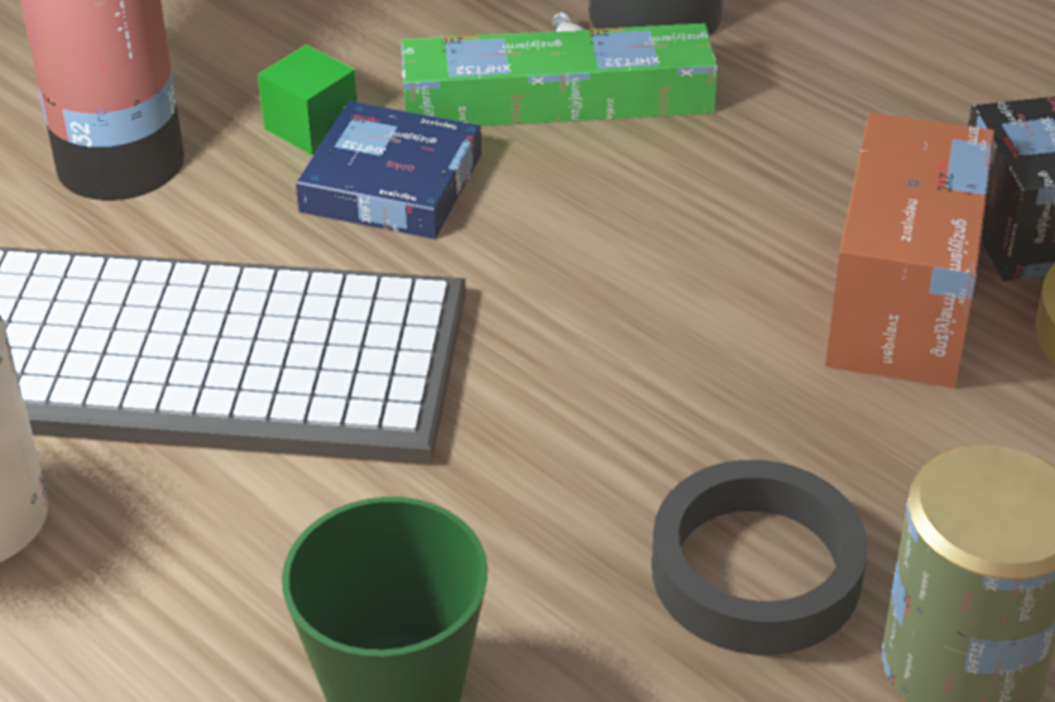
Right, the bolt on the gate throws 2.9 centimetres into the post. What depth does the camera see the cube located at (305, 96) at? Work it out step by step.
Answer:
Physical size ~ 5.2 cm
Edge pixels: (261, 73), (338, 115)
Size in pixels = sqrt((338 - 261)**2 + (115 - 73)**2) = 88 px
Focal length ~ 1960 px
Distance = focal length * physical size / size in pixels = 1960 * 5.2 / 88 = 115.8 cm
